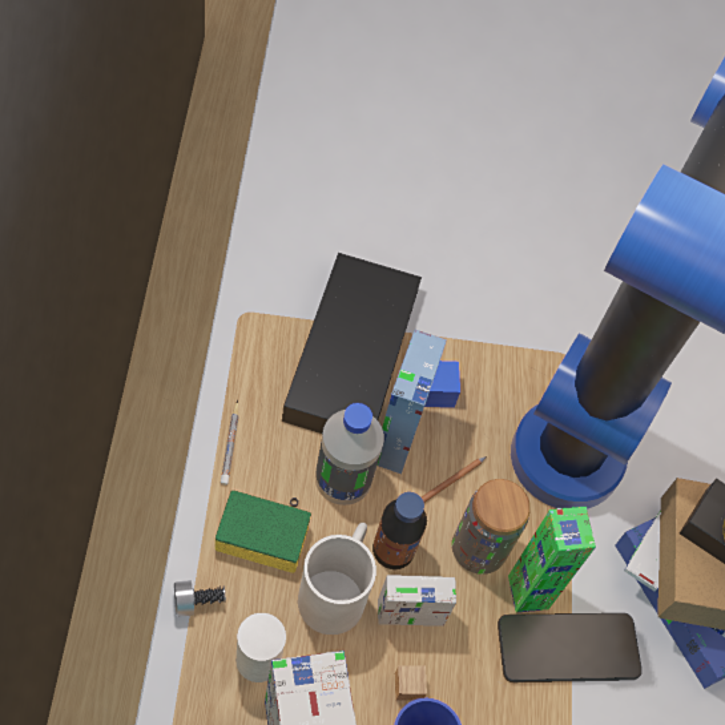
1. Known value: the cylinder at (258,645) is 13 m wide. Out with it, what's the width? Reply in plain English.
Roughly 0.05 m. The 13 m figure must have the wrong number or unit.
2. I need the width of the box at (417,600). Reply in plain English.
The box at (417,600): about 0.08 m.
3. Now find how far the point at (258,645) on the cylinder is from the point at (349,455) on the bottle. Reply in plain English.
~0.22 m
